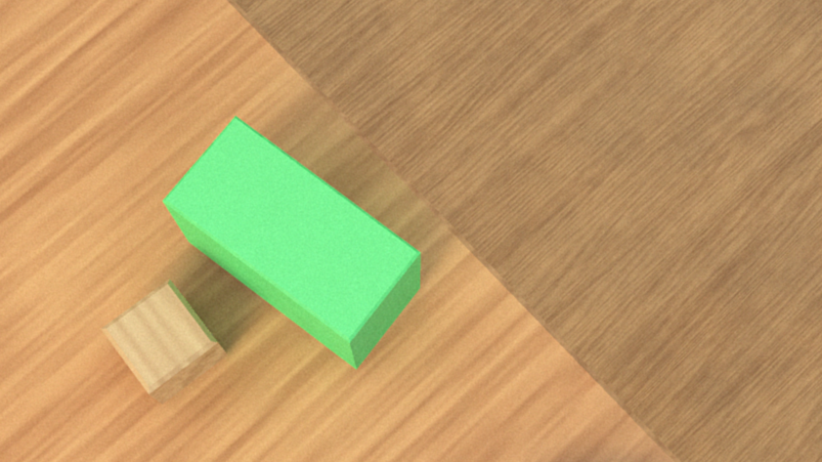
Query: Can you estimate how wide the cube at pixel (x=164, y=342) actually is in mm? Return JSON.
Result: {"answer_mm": 23}
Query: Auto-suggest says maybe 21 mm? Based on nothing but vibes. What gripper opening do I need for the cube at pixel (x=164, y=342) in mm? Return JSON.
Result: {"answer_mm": 23}
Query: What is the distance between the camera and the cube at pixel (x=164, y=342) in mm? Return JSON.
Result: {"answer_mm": 376}
